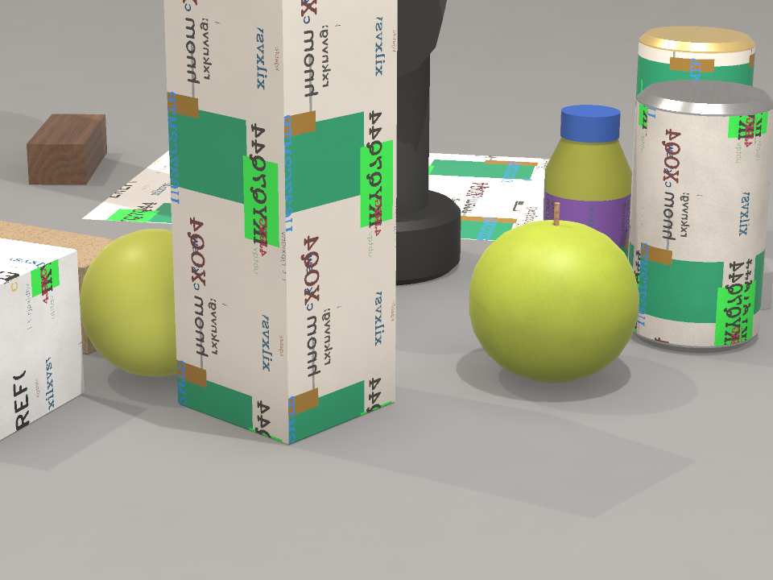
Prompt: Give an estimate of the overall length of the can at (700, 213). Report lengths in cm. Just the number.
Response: 13.1

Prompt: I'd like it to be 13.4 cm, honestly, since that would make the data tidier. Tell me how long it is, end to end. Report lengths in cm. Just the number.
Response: 13.1

